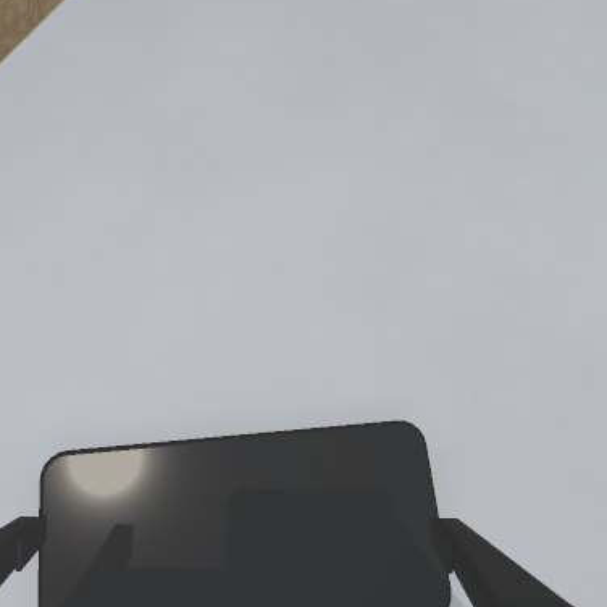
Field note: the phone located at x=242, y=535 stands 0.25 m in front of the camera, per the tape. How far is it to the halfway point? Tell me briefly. It works out to 0.125 m.
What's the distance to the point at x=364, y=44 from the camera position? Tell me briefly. The depth is 0.325 m.
